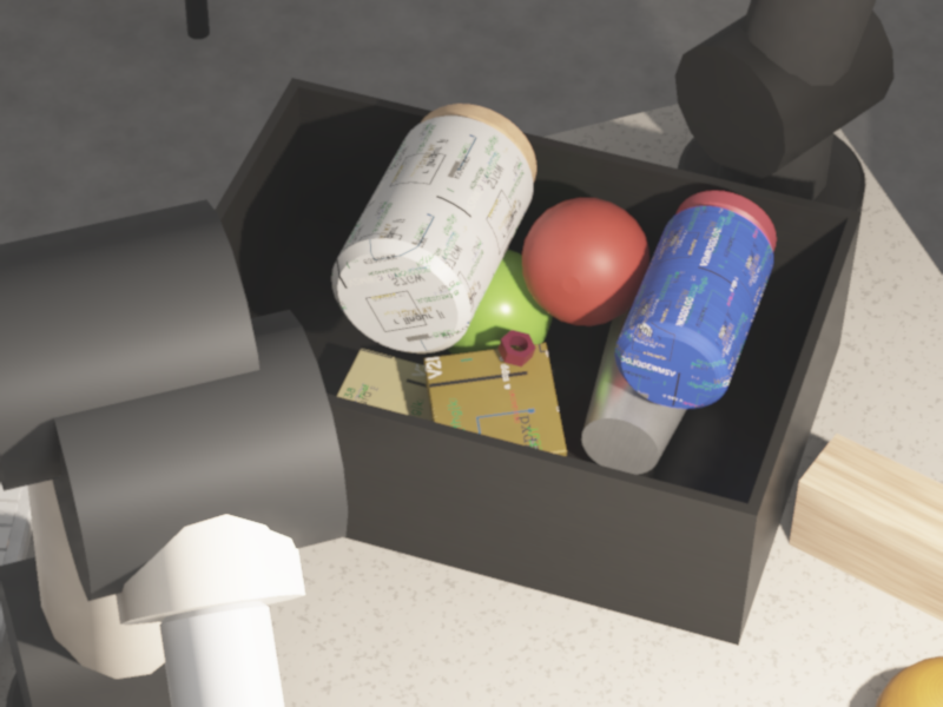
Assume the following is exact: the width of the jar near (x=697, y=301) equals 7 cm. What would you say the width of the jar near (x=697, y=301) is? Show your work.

Physical span: about 7.0 cm (your figure)
No estimate is needed, so the answer is 7.0 cm.
